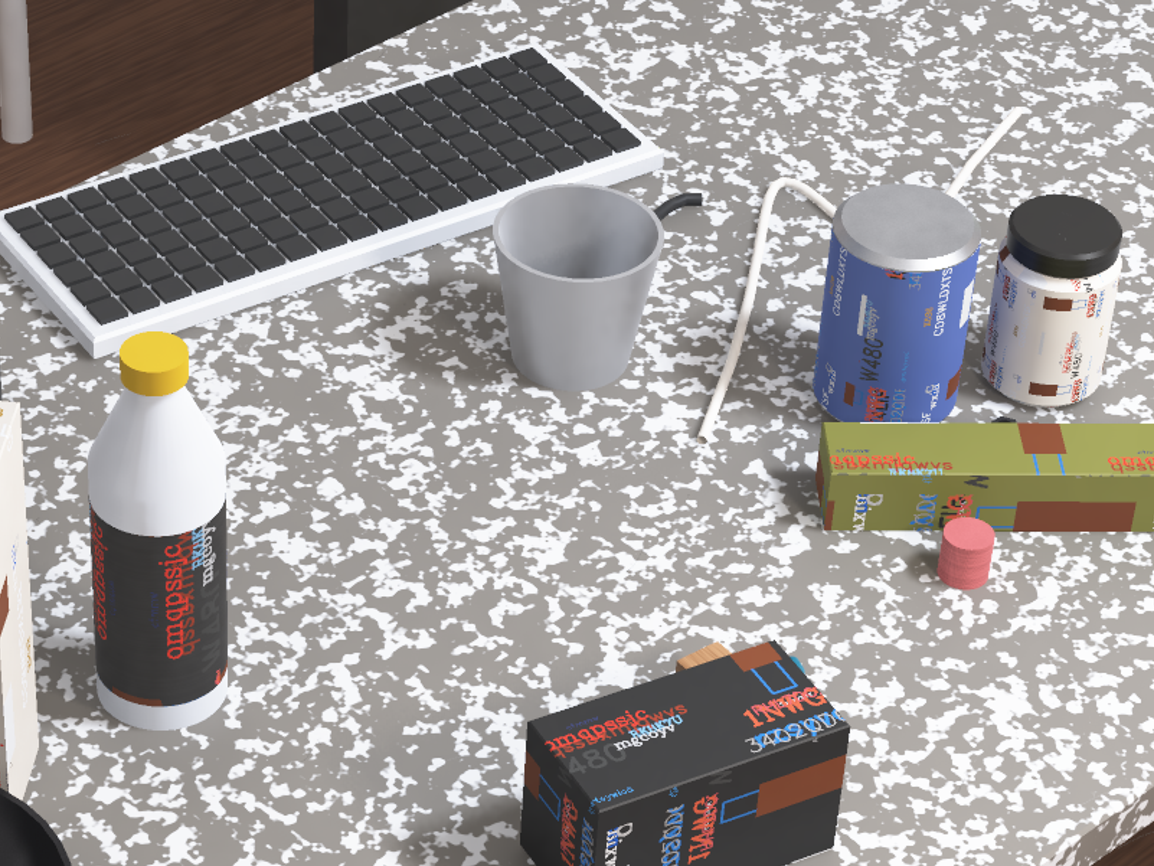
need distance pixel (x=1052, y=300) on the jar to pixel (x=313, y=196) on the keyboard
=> 0.41 m
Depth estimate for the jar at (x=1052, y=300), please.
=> 1.87 m
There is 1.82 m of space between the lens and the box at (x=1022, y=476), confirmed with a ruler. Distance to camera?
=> 1.82 m
